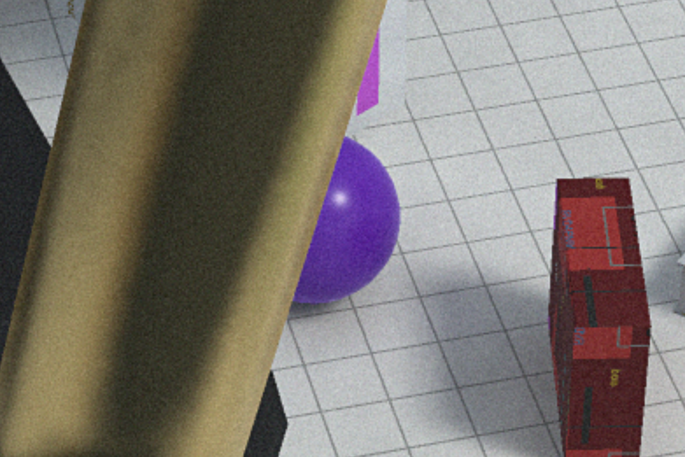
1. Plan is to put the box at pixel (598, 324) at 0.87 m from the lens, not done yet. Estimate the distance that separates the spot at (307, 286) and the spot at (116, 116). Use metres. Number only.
0.379
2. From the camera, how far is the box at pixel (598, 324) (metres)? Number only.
1.141
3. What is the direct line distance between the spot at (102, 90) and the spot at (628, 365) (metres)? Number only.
0.353
